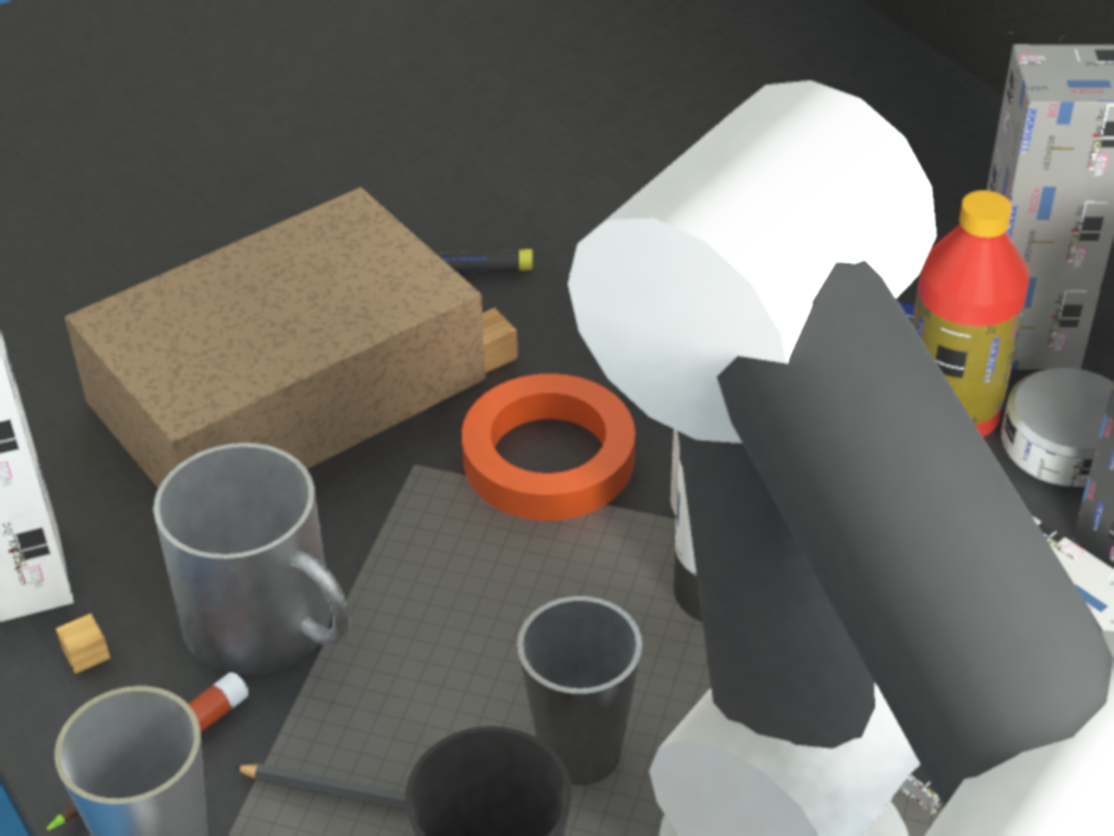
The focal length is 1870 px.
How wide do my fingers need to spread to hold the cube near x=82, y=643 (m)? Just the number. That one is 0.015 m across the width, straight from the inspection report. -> 0.015
